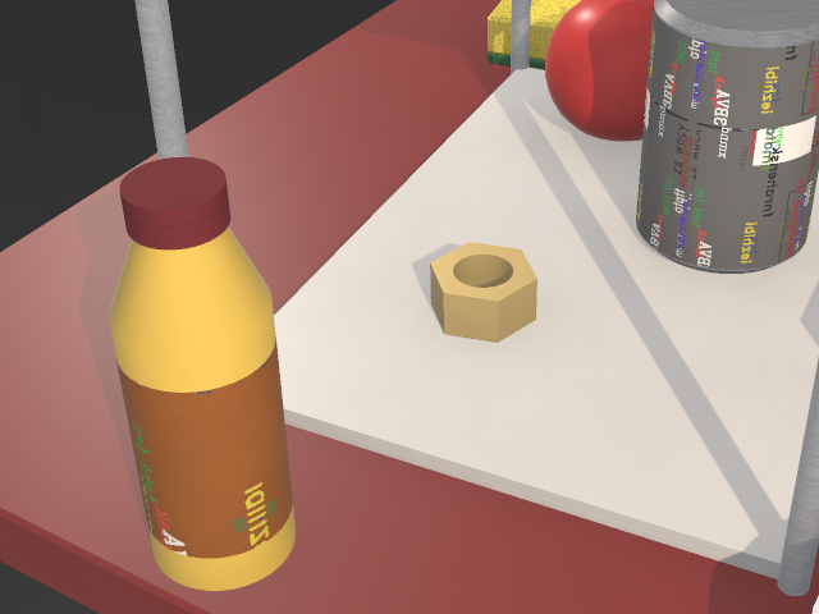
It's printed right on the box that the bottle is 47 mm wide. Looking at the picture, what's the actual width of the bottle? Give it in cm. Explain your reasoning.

Actual span ≈ 4.7 cm (given)
Answer: 4.7 cm
